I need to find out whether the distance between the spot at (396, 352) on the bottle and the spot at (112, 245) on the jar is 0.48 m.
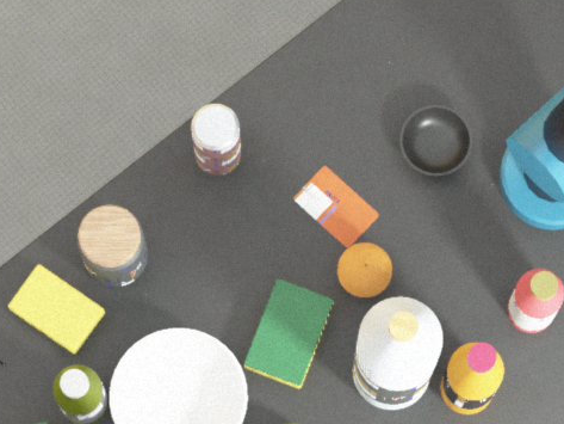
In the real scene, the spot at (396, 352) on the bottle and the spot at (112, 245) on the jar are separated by 0.37 m, point to point.
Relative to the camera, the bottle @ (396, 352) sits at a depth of 2.72 m.
